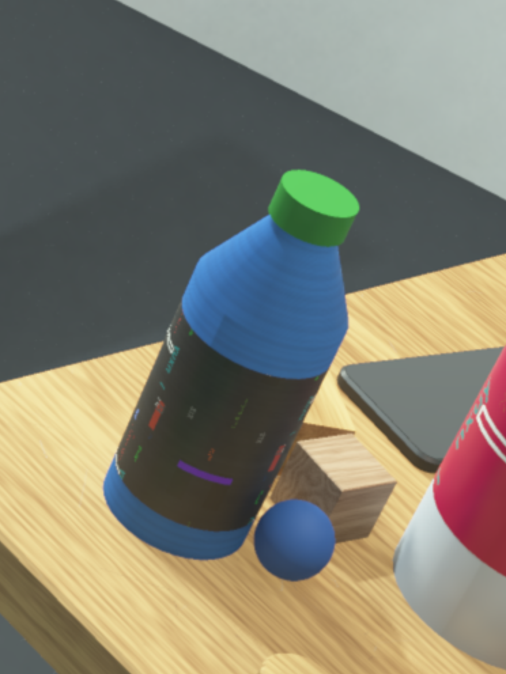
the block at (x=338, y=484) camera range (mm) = 814
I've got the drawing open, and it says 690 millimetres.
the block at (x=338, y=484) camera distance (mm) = 690
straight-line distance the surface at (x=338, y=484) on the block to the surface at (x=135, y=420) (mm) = 75
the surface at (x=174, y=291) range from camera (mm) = 2453
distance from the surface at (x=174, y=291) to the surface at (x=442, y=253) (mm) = 507
